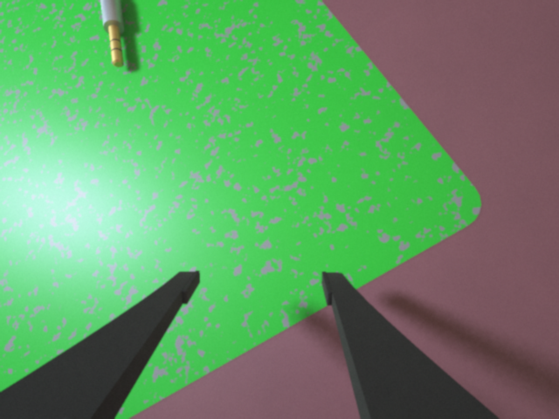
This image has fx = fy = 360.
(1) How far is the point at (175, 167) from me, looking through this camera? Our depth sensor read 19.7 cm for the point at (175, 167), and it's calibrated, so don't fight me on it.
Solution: 19.7 cm
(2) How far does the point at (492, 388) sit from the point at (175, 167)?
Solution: 17.3 cm
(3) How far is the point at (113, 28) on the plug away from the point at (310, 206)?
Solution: 17.3 cm
